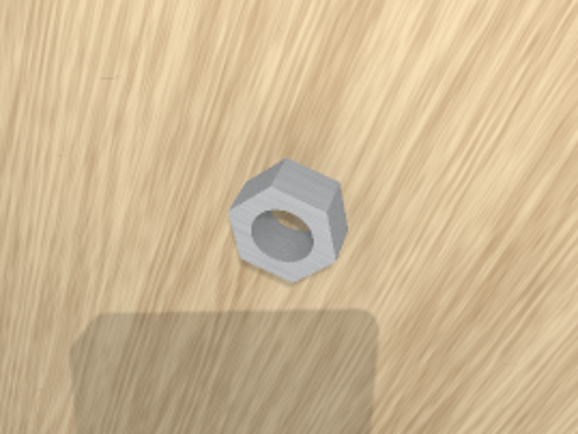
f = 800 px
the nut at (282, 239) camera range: 10.4 inches.
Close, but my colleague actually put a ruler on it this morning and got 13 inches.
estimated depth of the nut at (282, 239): 13 inches.
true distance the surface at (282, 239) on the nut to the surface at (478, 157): 3.4 inches.
